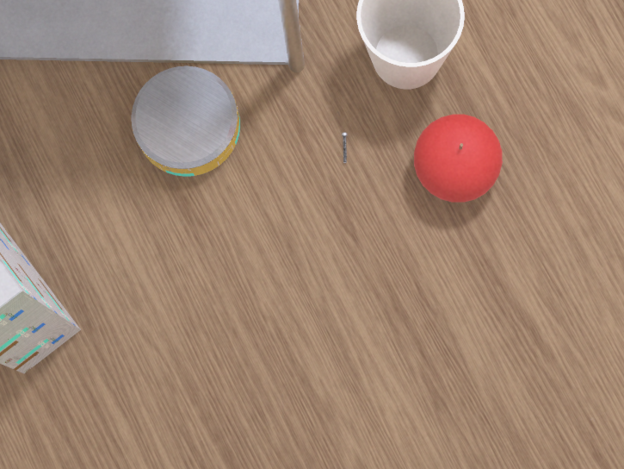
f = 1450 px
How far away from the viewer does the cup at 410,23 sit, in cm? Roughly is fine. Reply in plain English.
The distance from the camera to the cup at 410,23 is 119 centimetres.
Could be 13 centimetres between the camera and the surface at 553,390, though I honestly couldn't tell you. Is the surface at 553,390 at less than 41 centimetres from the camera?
Nope
